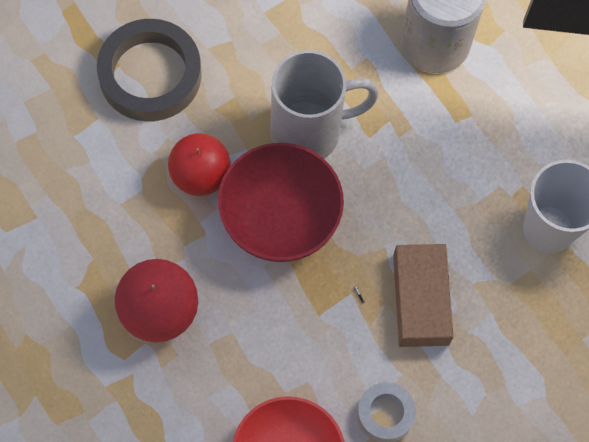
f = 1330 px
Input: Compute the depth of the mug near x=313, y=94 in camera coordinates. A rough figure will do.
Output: Roughly 4 ft
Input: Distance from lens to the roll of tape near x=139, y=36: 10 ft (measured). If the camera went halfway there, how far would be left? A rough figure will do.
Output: 5 ft
